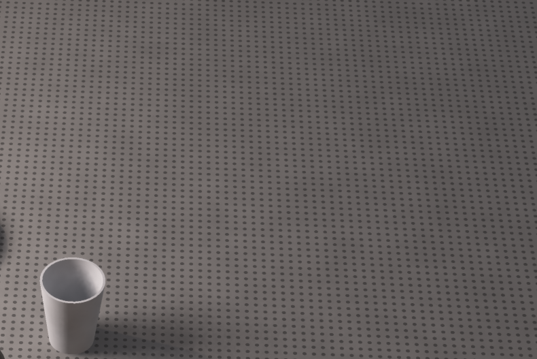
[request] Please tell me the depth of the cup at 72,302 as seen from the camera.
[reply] around 2.74 m
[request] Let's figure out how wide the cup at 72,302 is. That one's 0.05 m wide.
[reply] 0.05 m
